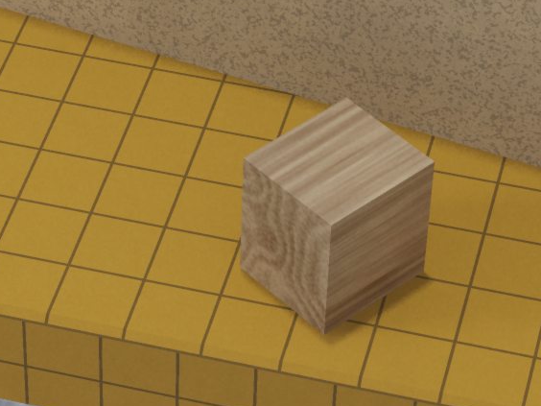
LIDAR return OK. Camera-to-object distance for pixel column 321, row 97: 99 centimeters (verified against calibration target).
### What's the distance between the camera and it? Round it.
99 centimeters.

